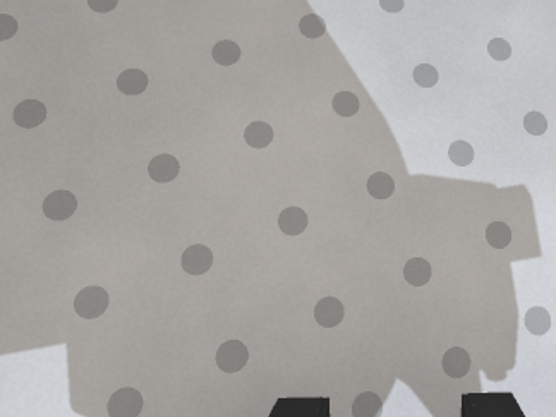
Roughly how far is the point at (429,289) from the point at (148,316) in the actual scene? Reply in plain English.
It comes to 5.9 centimeters.

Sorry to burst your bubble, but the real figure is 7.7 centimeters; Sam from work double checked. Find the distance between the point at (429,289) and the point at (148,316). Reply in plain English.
7.7 centimeters, going by the figure you gave.

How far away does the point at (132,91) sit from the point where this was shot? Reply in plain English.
The camera is 16.6 centimeters from the point at (132,91).

